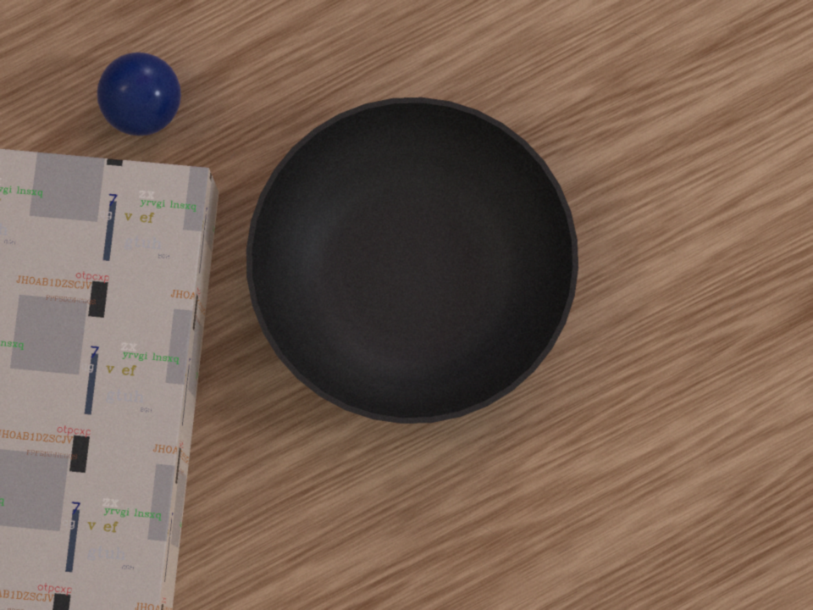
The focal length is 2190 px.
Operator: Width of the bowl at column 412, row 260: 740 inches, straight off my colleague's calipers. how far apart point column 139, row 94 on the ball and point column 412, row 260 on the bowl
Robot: 6.6 inches
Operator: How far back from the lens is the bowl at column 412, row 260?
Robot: 45.6 inches
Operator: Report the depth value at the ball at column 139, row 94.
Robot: 44.7 inches
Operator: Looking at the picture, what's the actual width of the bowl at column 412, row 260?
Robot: Roughly 6.6 inches. The 740 inches figure must have the wrong number or unit.
